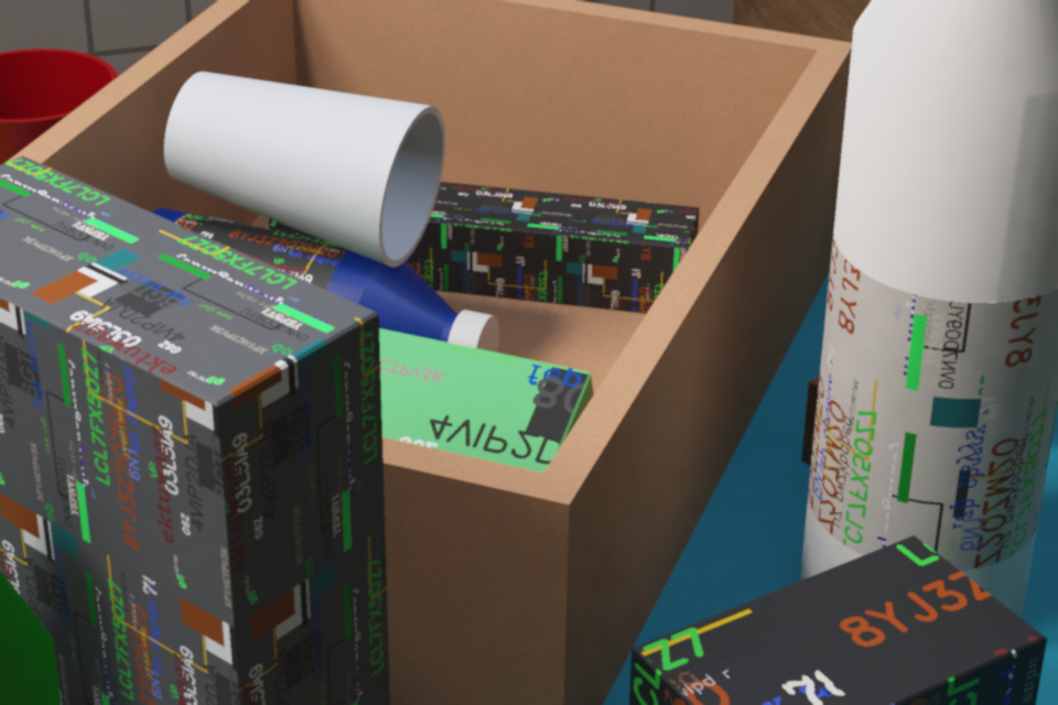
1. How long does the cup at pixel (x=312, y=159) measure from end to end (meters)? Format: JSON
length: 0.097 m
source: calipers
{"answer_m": 0.097}
